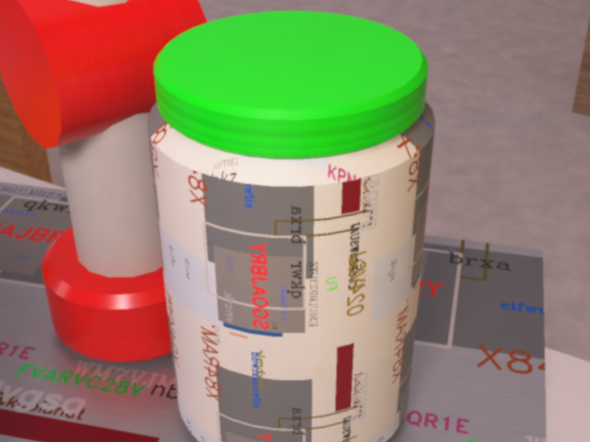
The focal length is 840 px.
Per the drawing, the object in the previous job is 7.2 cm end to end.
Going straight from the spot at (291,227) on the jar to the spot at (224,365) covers 6.1 cm.
